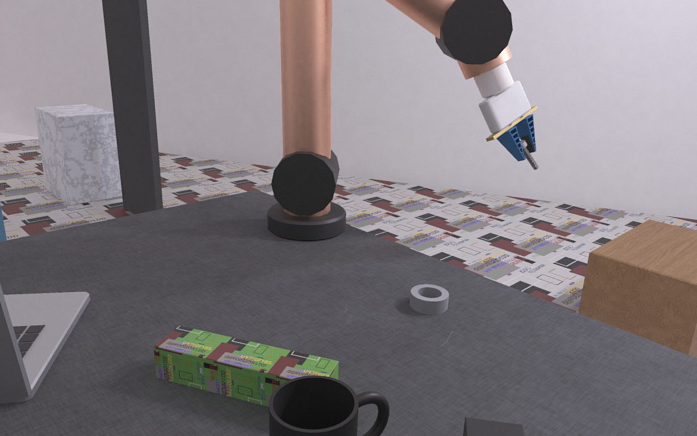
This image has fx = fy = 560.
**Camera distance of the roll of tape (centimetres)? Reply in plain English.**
Measured from the camera, the roll of tape is 71.7 cm away.

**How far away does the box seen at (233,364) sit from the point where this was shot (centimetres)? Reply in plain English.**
The box seen at (233,364) is at a depth of 53.5 cm.

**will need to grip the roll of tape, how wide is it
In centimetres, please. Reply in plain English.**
Measured across, the roll of tape comes to 4.9 cm.

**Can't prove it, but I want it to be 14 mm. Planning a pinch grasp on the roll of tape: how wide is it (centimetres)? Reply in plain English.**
Width-wise, the roll of tape comes in at 4.9 cm.

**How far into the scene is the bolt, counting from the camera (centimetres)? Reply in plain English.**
Relative to the camera, the bolt sits at a depth of 95.3 cm.

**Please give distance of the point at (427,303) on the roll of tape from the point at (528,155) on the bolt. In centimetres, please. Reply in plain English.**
Going straight from the point at (427,303) on the roll of tape to the point at (528,155) on the bolt covers 38.1 cm.

